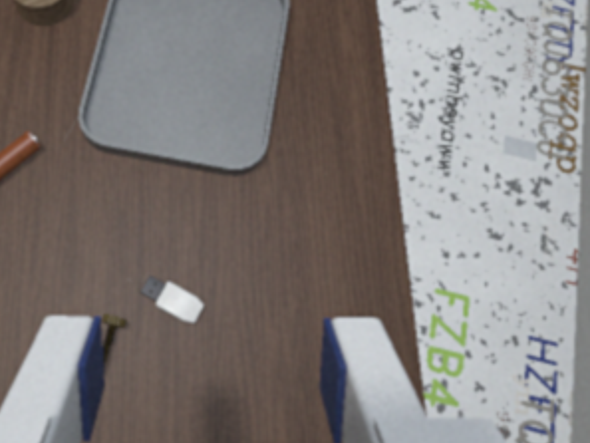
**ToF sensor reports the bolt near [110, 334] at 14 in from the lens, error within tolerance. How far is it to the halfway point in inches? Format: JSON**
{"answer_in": 7}

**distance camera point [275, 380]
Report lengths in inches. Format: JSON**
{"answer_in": 14.8}

